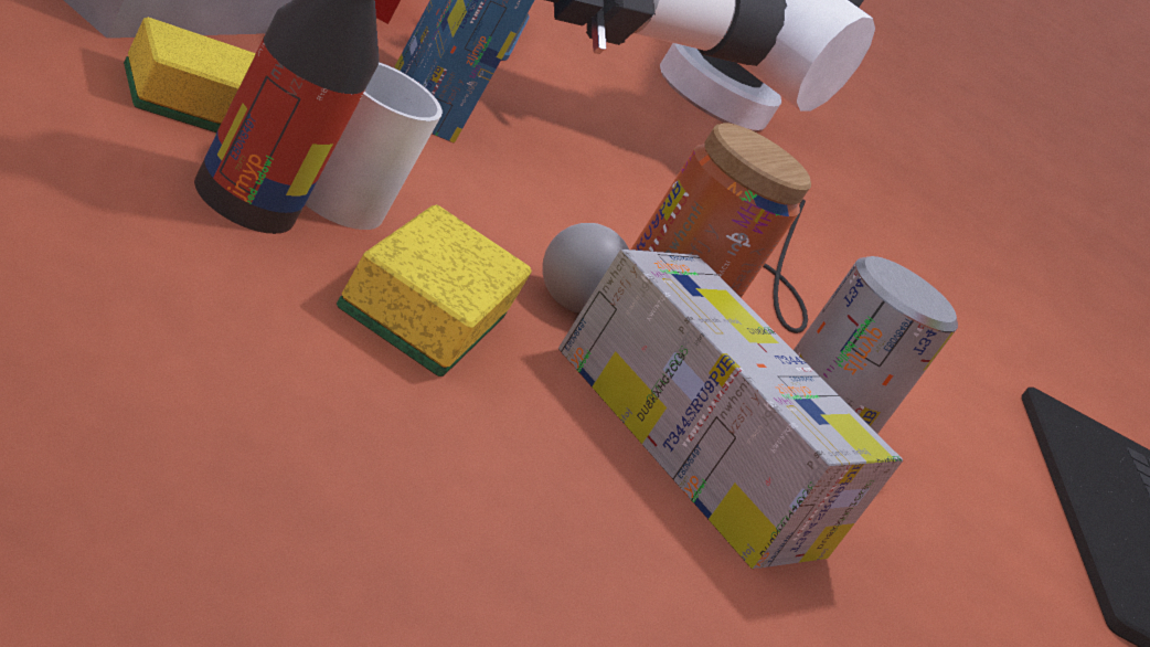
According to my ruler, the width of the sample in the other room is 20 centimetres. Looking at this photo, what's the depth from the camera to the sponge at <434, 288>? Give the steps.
Physical size ≈ 8.1 cm
Edge pixels: (373, 247), (492, 327)
Size in pixels = √((492 − 373)² + (327 − 247)²) = 143 px
Focal length ≈ 1680 px
Depth = focal length × physical size / size in pixels = 1680 × 8.1 / 143 = 95.2 cm
